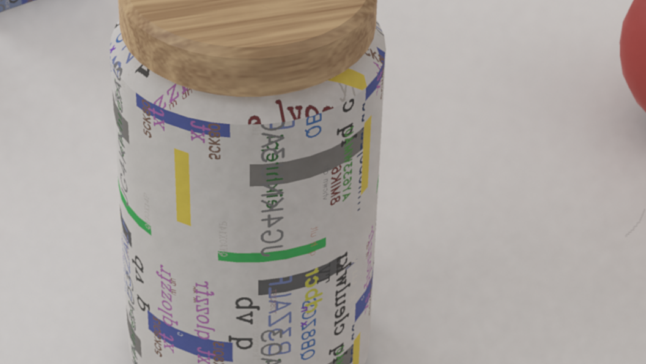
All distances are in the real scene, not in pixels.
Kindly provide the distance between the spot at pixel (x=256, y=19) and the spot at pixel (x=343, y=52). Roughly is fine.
1 inch
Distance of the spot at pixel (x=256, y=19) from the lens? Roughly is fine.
17 inches
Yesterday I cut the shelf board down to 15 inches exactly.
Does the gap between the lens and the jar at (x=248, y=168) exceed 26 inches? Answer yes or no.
no
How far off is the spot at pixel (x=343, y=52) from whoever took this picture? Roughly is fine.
17 inches
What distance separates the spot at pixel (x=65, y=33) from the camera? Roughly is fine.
26 inches
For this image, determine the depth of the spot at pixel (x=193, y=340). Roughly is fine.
19 inches
